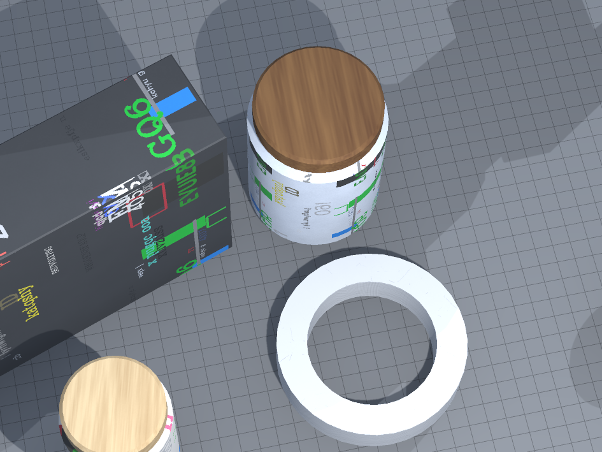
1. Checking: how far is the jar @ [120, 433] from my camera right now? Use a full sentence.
The range from the camera to the jar @ [120, 433] is 85.9 cm.
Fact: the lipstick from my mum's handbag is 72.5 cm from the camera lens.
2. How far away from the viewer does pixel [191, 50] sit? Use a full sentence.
Pixel [191, 50] sits 108.1 cm from the camera.
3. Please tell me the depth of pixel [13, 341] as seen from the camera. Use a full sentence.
The camera is separated from pixel [13, 341] by 95.8 cm.
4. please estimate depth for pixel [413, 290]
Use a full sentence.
The distance from the camera to pixel [413, 290] is 99.3 cm.
